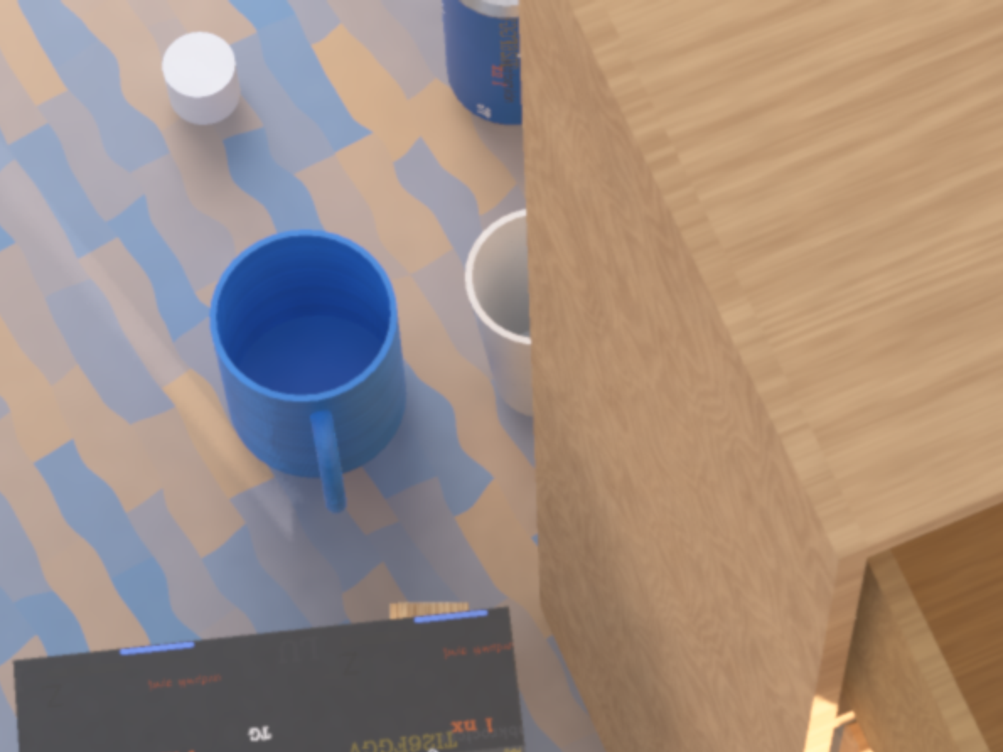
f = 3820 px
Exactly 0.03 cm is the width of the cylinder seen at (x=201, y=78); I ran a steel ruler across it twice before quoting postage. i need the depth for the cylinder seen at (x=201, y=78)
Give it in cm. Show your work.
0.03 cm can't be right, so I'll go by the picture.
True span ≈ 3.5 cm
Opposite edges: (168, 85), (237, 71)
Span in pixels = √((237 - 168)² + (85 - 71)²) = 70 px
Depth = focal length · true span / span in pixels = 3820 · 3.5 / 70 = 191.0 cm
